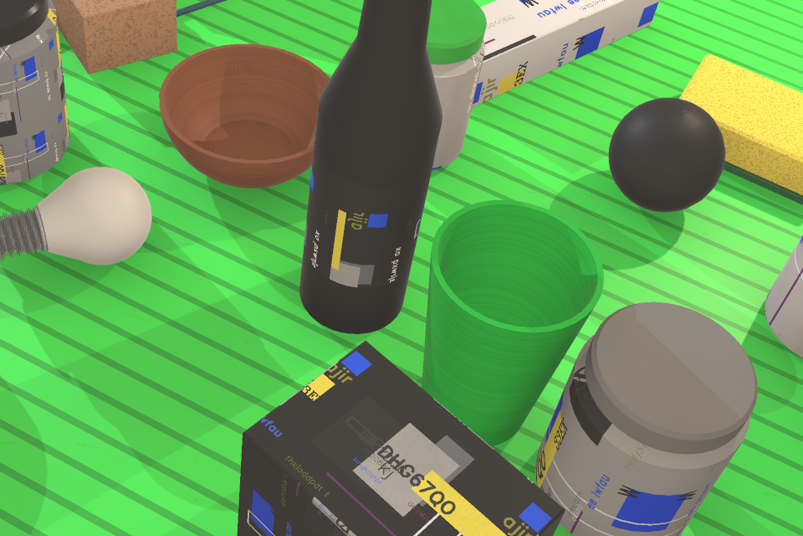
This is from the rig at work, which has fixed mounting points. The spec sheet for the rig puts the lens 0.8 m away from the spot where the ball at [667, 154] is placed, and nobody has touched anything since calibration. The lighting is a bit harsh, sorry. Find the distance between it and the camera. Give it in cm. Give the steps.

Depth = 80.0 cm, as given
No estimate is needed, so the answer is 80.0 cm.
